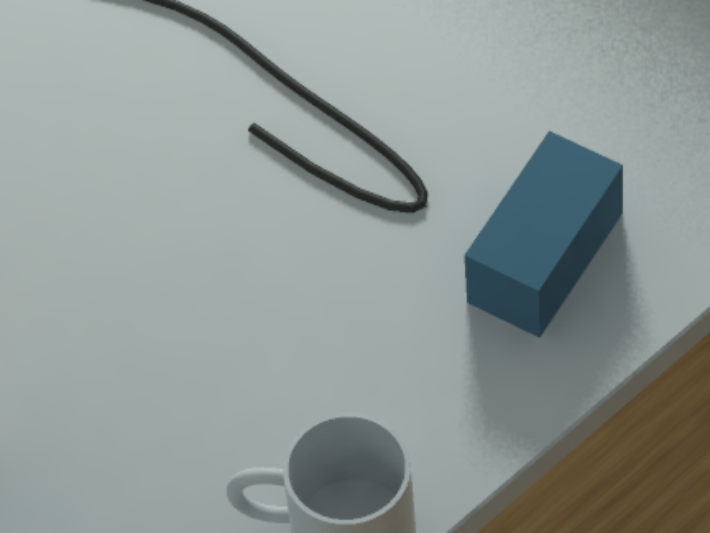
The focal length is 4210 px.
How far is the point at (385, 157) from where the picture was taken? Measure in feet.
About 8.8 feet
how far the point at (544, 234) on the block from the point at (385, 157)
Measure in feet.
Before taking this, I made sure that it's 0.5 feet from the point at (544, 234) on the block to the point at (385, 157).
0.5 feet
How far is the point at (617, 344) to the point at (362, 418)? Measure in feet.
About 0.7 feet
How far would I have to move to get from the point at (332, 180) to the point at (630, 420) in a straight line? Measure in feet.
About 2.3 feet
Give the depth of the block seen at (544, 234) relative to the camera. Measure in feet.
About 8.8 feet
